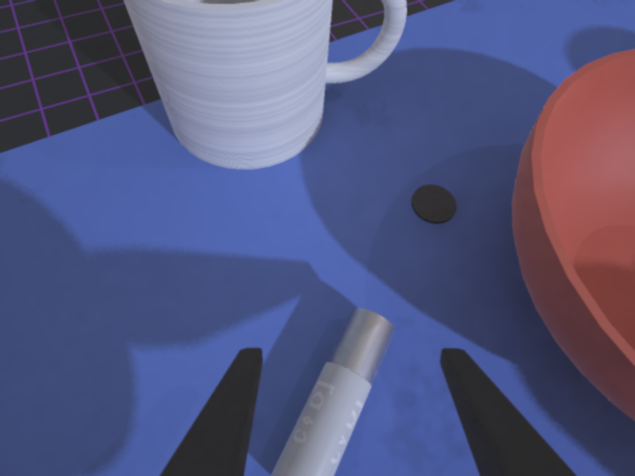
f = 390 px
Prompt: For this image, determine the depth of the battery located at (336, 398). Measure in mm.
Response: Seen from the camera, the battery located at (336, 398) lies at a depth of 131 millimetres.

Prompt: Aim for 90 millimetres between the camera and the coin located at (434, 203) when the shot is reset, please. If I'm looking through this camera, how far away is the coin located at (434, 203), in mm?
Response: The coin located at (434, 203) sits 190 millimetres from the camera.

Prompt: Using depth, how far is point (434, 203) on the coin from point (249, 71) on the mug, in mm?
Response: The straight-line distance between point (434, 203) on the coin and point (249, 71) on the mug is 103 millimetres.

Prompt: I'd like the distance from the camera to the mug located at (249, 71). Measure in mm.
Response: The mug located at (249, 71) is at a depth of 146 millimetres.

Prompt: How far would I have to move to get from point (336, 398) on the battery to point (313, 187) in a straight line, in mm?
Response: A string stretched from point (336, 398) on the battery to point (313, 187) would measure 100 millimetres.

